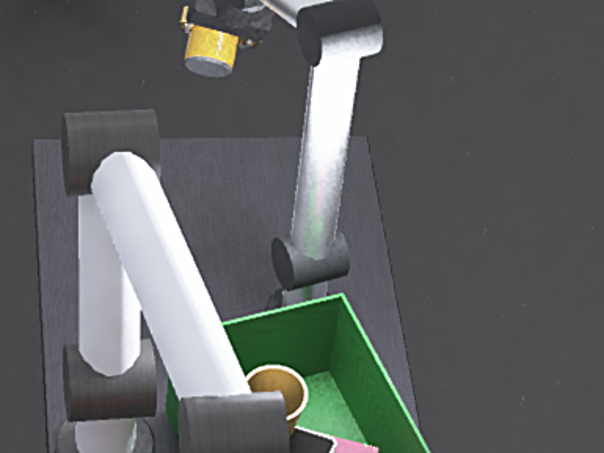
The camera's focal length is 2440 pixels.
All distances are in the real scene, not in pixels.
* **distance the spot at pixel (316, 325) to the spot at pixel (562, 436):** 1.06 metres
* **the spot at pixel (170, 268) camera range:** 3 metres
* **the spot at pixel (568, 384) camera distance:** 4.52 metres
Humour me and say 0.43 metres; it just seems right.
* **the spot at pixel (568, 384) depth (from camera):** 4.52 metres
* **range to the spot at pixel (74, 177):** 3.11 metres
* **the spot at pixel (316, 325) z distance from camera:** 3.51 metres
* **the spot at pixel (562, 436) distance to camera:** 4.43 metres
